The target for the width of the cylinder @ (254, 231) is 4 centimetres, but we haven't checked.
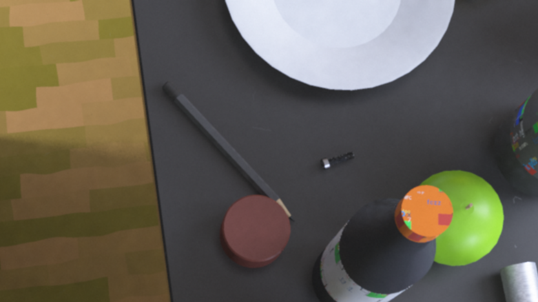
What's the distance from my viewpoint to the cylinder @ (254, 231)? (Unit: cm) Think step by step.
Actual span ≈ 5.0 cm
Edge pixels: (224, 216), (284, 246)
Span in the image = √((284 - 224)² + (246 - 216)²) = 67 px
Focal length ≈ 1160 px
Depth = focal length × actual span / span in the image = 1160 × 5.0 / 67 = 86.6 cm
